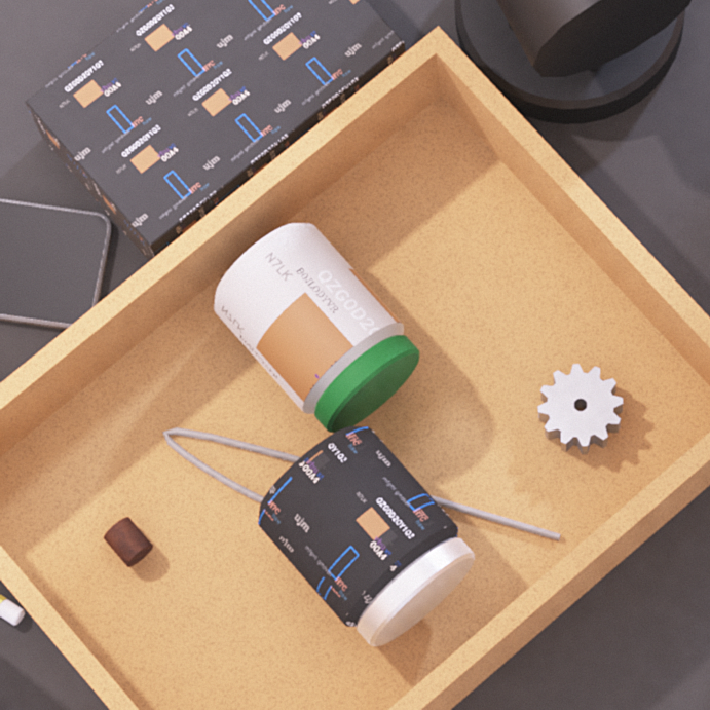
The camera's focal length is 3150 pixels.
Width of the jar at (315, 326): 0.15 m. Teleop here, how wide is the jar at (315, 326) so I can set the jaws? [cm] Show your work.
Physical size ~ 15.0 cm (as stated)
Answer: 15.0 cm
